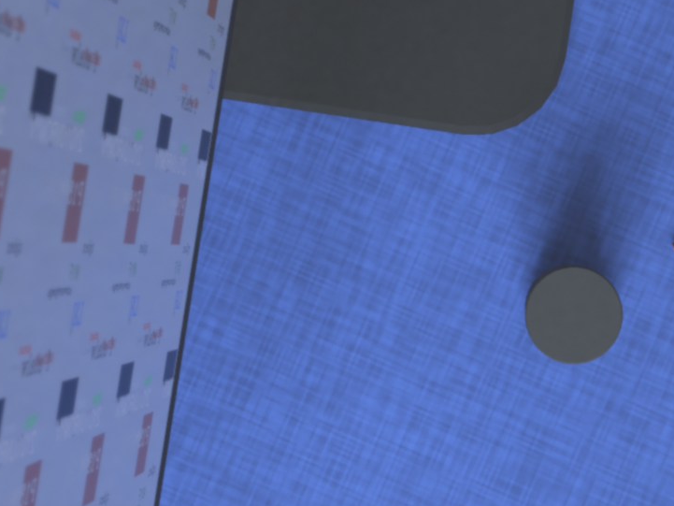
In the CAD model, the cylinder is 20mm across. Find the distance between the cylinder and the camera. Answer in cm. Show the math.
Actual span = 2.0 cm (from the question)
Edge pixels: (524, 314), (622, 314)
Span in the image = 622 - 524 = 98 px
Focal length ~ 1990 px
Depth = focal length * actual span / span in the image = 1990 * 2.0 / 98 = 40.6 cm
